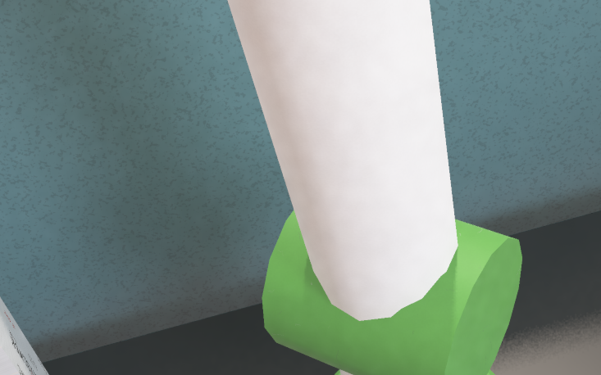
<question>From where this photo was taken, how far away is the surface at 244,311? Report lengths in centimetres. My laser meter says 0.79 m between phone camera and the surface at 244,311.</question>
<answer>79</answer>
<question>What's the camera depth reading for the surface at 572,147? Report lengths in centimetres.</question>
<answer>82.6</answer>
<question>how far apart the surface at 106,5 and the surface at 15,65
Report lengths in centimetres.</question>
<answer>7.2</answer>
